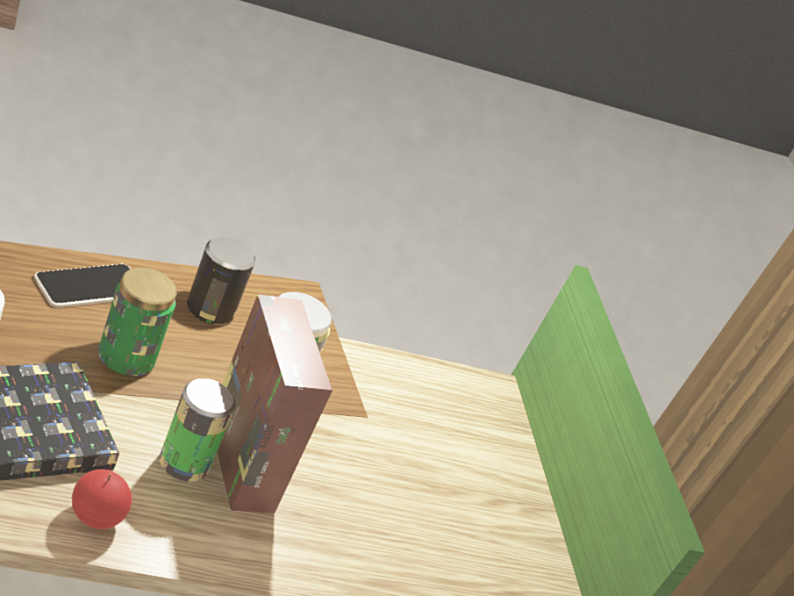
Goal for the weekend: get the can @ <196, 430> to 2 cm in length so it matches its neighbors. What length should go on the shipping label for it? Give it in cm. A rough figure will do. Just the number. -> 13
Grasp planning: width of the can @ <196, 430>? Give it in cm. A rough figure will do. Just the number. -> 6
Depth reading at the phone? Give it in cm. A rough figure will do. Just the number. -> 177
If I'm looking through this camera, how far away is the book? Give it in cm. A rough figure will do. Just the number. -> 149
